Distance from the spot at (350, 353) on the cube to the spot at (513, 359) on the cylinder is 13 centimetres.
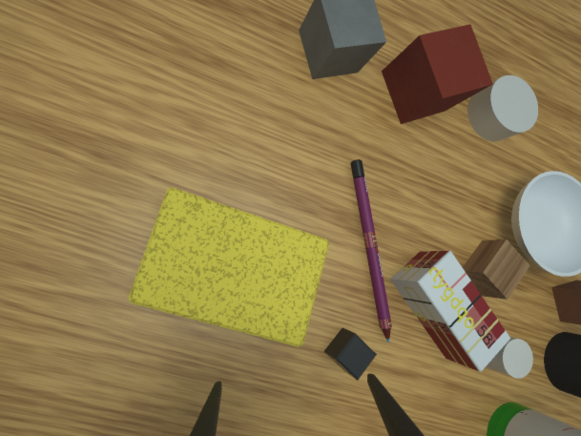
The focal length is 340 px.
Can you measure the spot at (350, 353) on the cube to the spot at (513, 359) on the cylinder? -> 13 centimetres
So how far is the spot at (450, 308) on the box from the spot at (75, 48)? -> Approx. 30.8 centimetres
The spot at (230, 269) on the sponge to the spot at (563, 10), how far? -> Approx. 42.4 centimetres
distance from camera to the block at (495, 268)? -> Approx. 27 centimetres
